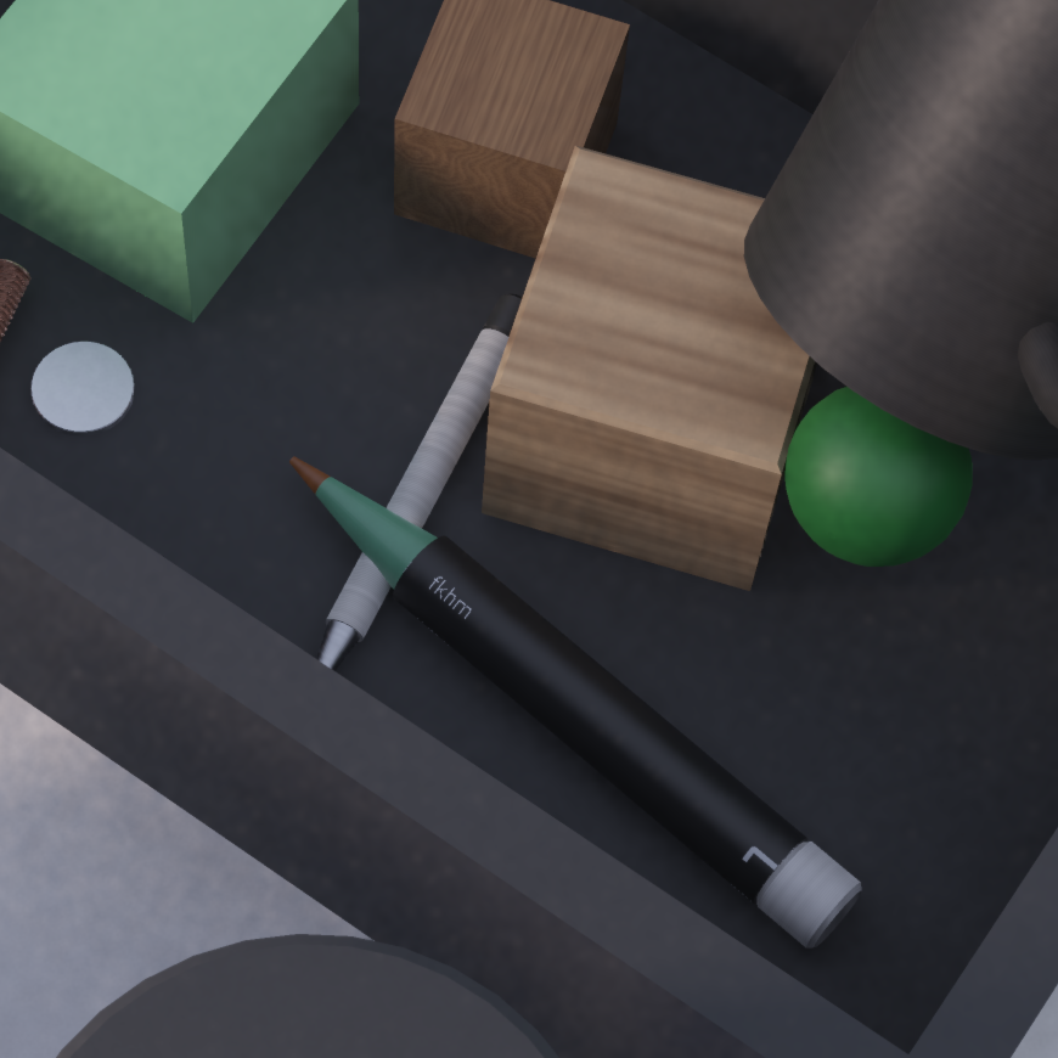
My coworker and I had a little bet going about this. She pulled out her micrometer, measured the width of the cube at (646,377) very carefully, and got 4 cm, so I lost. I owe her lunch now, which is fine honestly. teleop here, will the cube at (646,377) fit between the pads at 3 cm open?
nope
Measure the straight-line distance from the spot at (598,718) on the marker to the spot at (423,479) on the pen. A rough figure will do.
roughly 5 cm
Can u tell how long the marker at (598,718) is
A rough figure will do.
roughly 10 cm
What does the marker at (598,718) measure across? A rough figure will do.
roughly 1 cm
